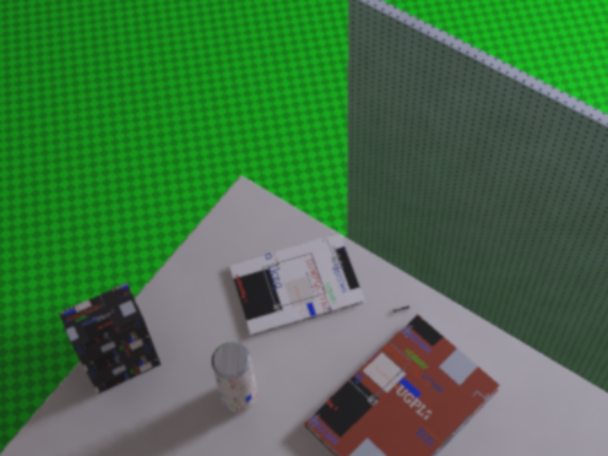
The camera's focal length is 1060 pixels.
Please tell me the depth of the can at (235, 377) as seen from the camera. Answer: 1.41 m.
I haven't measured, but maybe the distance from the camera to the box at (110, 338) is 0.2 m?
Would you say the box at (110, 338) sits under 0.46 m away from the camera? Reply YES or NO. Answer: NO.
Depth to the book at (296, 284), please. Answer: 1.61 m.
